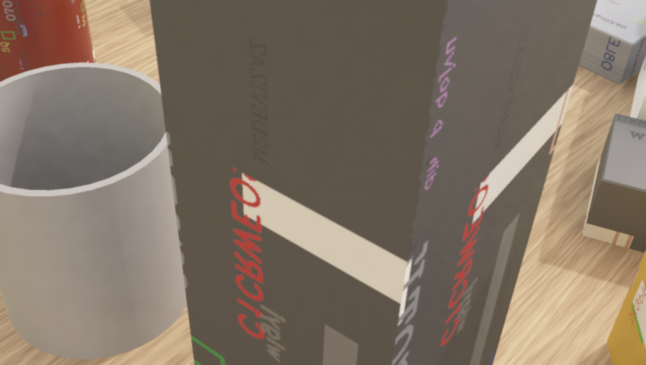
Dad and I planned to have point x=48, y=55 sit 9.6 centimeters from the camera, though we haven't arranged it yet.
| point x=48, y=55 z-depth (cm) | 41.5 |
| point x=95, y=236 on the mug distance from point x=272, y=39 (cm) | 15.9 |
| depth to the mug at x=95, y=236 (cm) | 28.1 |
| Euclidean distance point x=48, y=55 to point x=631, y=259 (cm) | 30.8 |
